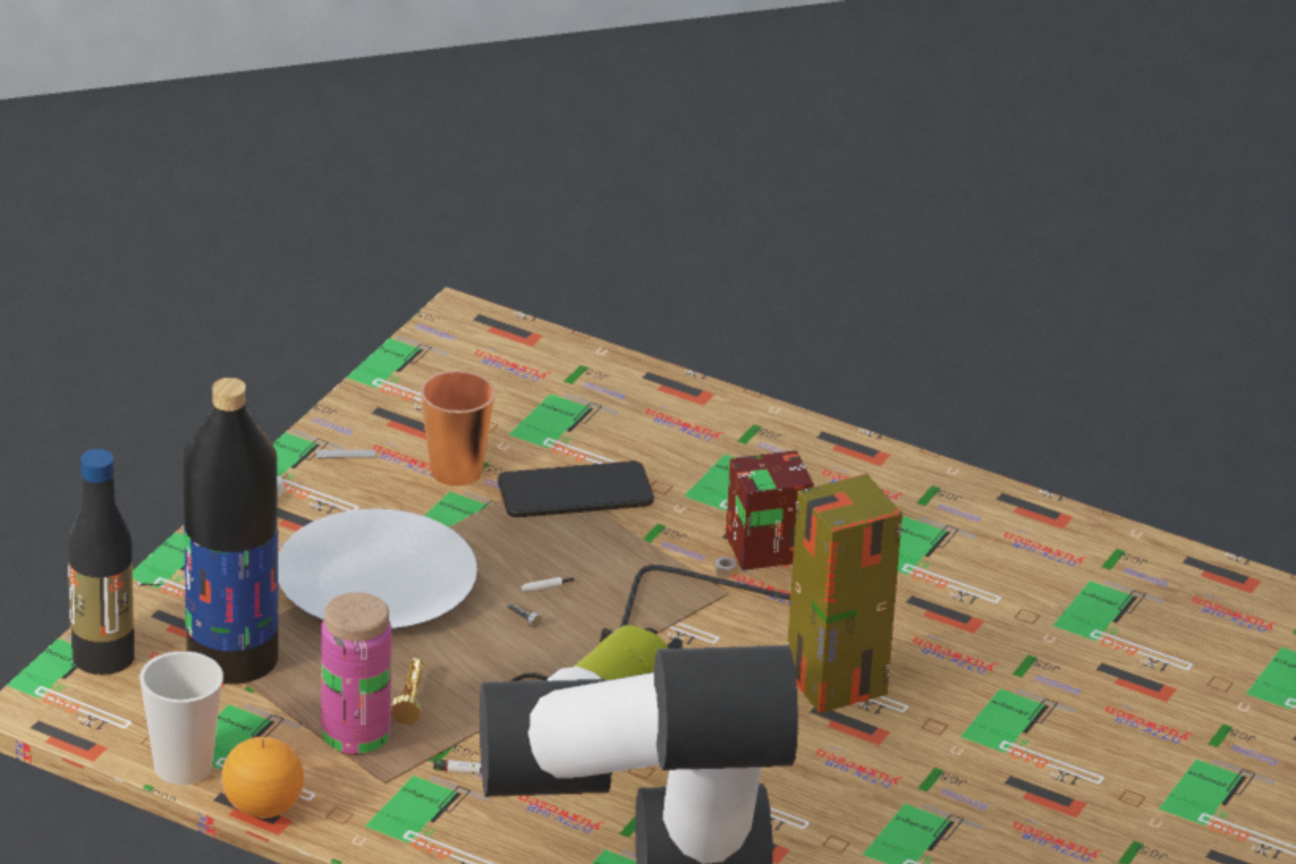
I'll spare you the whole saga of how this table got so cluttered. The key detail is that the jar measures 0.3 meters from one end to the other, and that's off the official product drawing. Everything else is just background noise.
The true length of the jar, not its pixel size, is 0.3 meters.
